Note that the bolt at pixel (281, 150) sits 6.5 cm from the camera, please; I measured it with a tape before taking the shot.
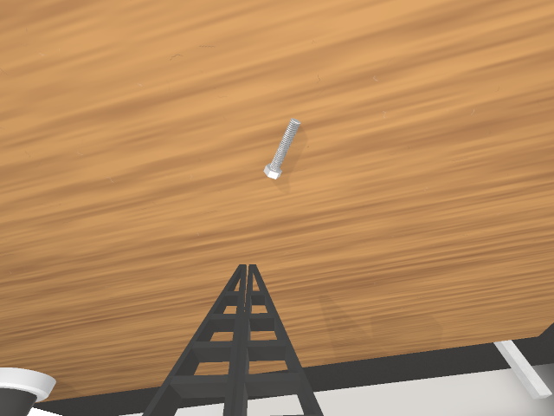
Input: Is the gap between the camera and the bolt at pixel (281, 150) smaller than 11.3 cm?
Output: yep
